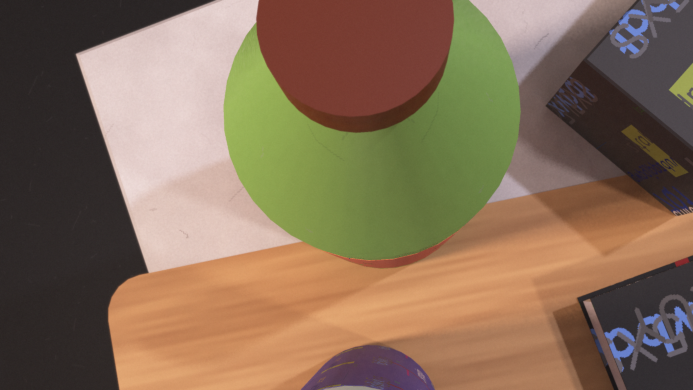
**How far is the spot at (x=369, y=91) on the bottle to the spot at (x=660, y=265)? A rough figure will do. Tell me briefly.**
About 23 cm apart.

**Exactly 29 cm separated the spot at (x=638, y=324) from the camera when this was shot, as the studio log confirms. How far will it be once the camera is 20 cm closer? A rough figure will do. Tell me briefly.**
That would be 9 cm.

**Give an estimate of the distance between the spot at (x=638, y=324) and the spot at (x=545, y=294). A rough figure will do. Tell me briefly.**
I get 4 cm.

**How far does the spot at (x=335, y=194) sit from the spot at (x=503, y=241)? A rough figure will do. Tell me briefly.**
It comes to 17 cm.

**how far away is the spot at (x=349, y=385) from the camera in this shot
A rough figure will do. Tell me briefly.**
It's 19 cm away.

